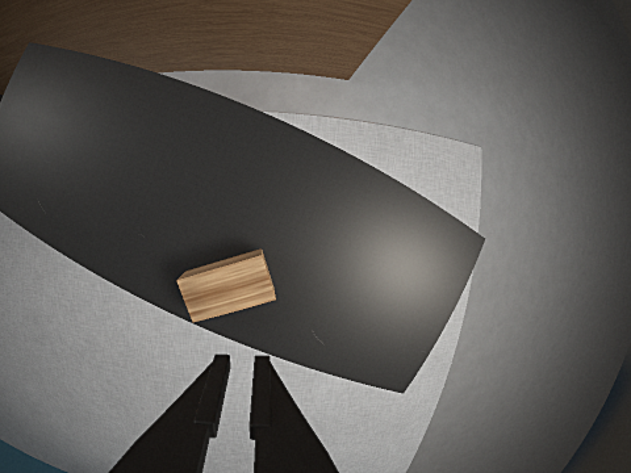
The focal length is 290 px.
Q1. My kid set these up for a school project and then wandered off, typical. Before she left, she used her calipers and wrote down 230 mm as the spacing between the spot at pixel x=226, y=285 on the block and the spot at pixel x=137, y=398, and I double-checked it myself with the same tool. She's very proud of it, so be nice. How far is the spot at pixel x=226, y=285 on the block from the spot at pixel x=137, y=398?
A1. I get 230 mm.

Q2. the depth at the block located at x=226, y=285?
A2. The camera is 251 mm from the block located at x=226, y=285.

